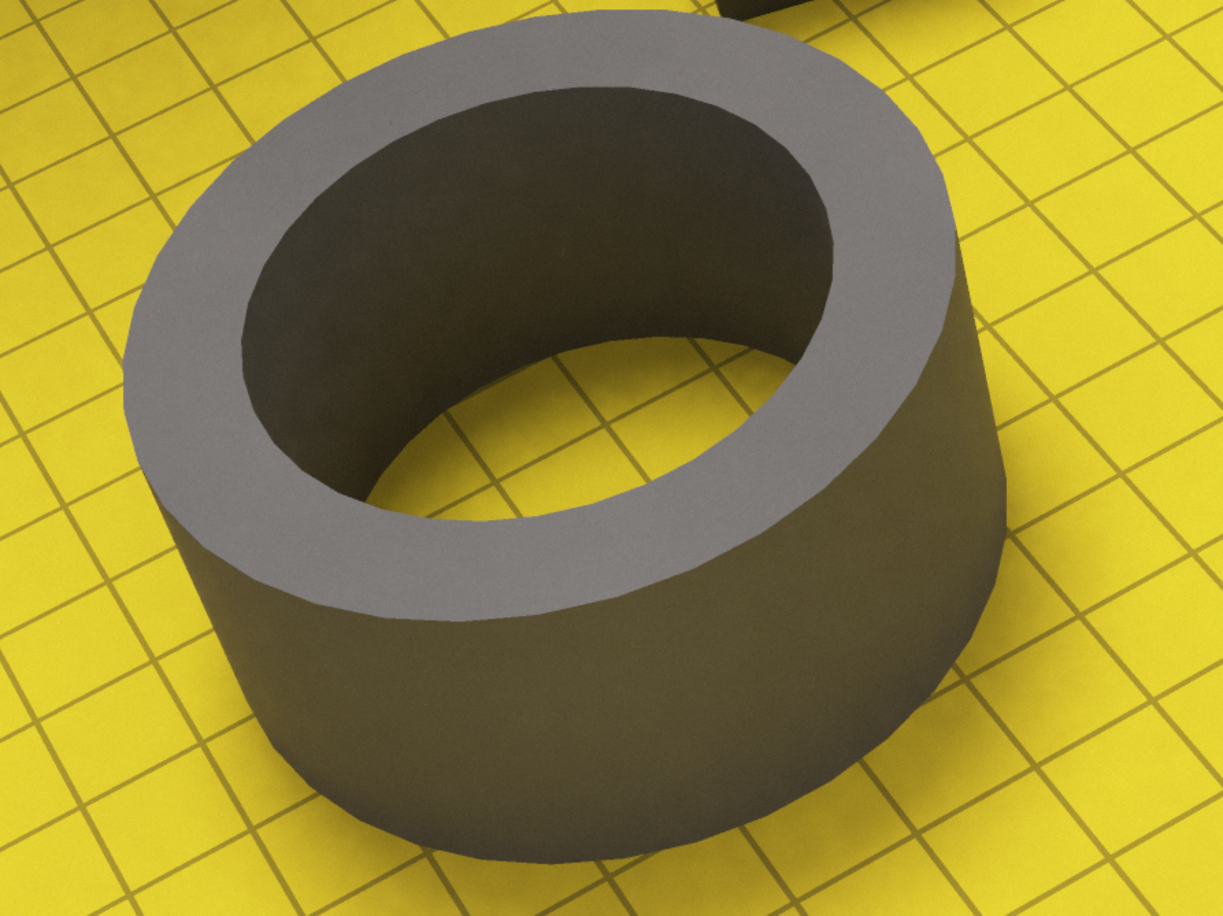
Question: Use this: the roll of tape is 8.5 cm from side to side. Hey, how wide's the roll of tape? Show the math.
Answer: True span ≈ 8.5 cm (from the question)
So the width is 8.5 cm.
